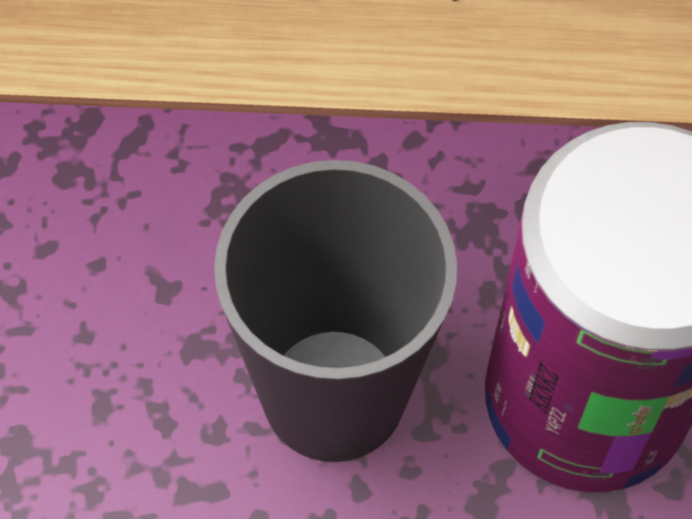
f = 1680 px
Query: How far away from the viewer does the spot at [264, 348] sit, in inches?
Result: 17.5 inches.
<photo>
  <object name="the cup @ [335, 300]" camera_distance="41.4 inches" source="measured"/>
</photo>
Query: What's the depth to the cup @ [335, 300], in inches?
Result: 41.4 inches.
